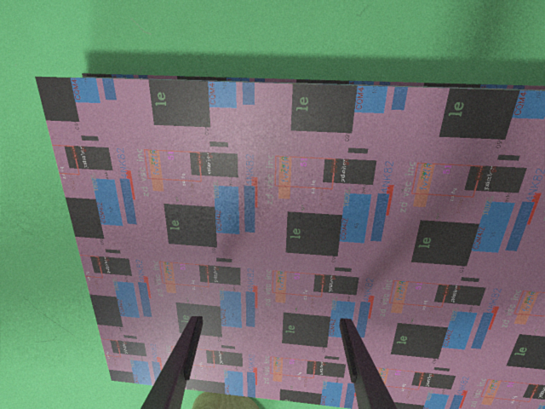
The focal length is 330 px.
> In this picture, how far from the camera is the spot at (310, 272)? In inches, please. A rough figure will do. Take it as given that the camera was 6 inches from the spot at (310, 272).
6
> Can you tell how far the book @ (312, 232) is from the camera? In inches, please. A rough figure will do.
6
